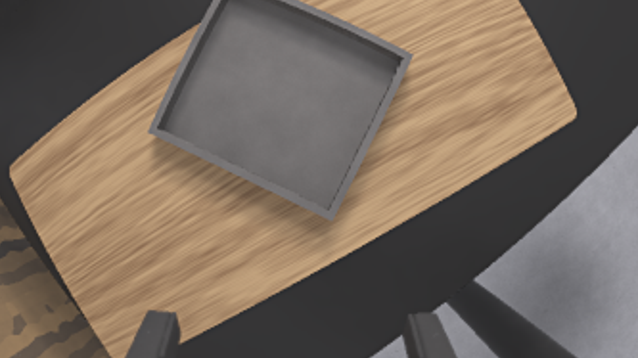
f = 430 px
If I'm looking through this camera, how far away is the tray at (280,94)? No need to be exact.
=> 40 centimetres
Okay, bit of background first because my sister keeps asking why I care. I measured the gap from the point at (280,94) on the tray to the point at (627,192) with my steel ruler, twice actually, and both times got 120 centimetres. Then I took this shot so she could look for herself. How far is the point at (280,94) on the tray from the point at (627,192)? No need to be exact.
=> 120 centimetres
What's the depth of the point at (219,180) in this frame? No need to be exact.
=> 39 centimetres
